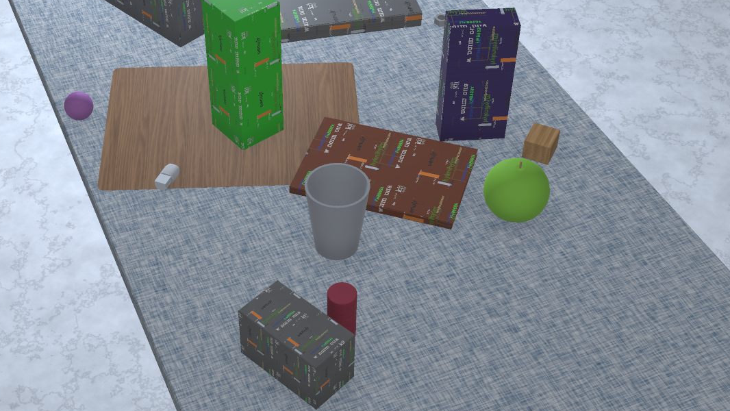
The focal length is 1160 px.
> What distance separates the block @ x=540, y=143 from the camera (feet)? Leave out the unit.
5
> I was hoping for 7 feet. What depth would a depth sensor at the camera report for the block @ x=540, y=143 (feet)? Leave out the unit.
5
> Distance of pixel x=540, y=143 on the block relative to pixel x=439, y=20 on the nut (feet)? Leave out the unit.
1
